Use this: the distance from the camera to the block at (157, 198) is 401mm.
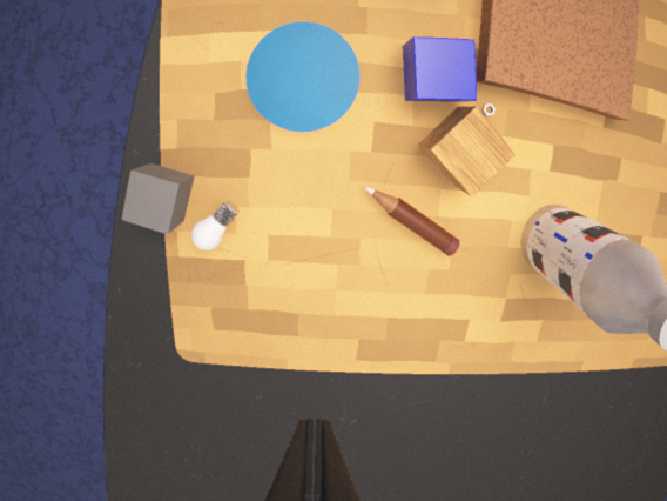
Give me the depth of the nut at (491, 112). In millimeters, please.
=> Approximately 427mm.
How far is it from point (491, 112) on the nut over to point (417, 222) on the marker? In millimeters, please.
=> Approximately 146mm.
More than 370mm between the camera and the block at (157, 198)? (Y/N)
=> Y.
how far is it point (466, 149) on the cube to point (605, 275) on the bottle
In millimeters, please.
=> Approximately 168mm.
